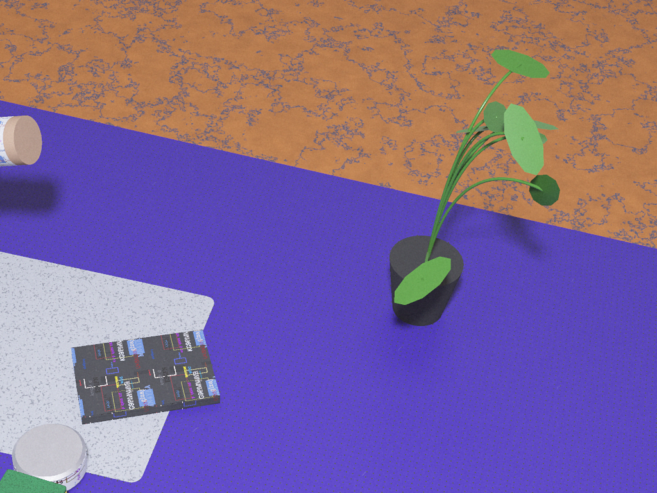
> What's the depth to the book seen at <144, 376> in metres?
1.48 meters
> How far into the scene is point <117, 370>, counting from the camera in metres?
1.48 meters
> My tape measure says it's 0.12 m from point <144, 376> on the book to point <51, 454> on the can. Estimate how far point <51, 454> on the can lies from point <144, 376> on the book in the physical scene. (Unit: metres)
0.12 meters
